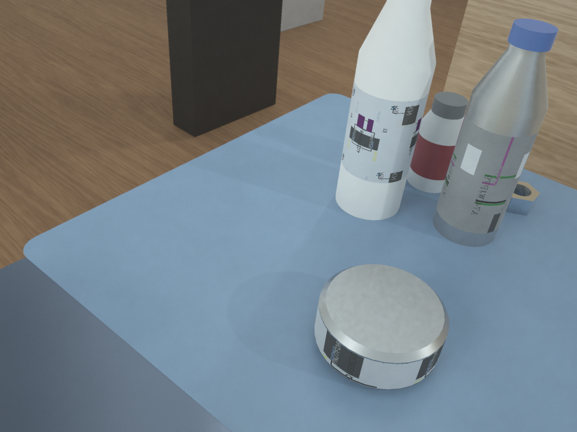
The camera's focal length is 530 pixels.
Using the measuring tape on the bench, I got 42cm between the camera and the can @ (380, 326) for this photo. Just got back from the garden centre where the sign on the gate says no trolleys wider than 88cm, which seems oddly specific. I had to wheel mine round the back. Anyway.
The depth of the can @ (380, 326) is 42cm.
